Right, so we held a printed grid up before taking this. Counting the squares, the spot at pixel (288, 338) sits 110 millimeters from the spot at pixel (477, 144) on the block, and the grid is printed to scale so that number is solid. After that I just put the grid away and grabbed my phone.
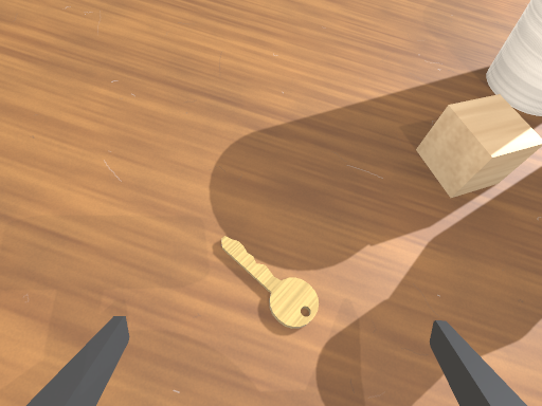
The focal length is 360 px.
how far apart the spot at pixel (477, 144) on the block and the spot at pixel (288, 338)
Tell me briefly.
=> 110 millimeters
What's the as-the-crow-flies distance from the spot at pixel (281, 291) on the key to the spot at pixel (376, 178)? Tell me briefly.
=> 75 millimeters
